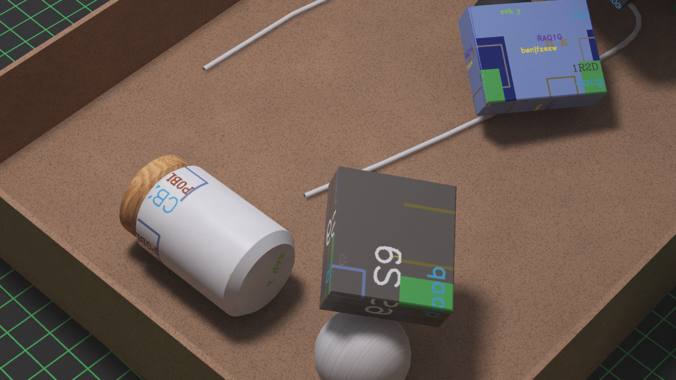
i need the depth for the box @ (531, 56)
37.8 inches

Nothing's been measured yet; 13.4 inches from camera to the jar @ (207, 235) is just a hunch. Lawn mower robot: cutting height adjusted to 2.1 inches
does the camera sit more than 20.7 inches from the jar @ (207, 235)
yes

